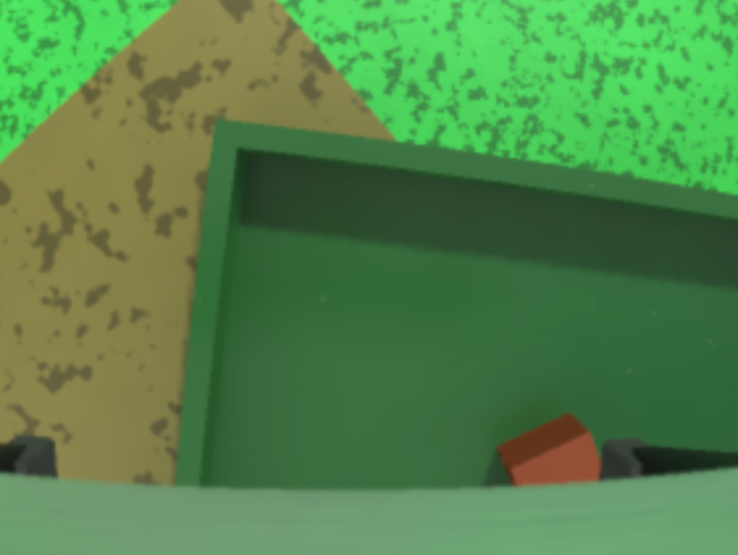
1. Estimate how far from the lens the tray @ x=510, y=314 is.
Around 25.1 centimetres.
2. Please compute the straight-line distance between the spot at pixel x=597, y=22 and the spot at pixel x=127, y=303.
Around 18.8 centimetres.
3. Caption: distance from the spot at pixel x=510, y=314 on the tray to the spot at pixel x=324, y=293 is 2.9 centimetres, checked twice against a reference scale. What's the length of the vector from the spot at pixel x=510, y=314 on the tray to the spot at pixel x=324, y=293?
2.9 centimetres.
